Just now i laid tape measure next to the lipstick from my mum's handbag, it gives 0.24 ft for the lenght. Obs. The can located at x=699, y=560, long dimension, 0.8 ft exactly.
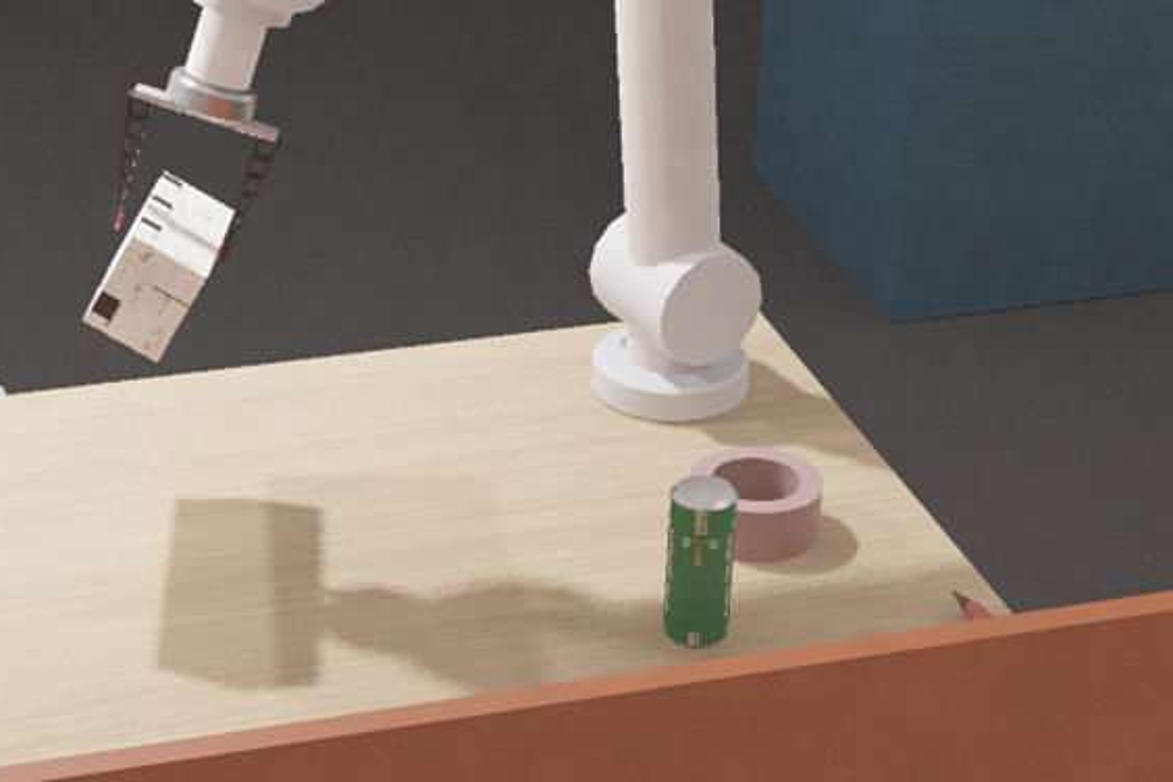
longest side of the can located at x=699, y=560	0.8 ft
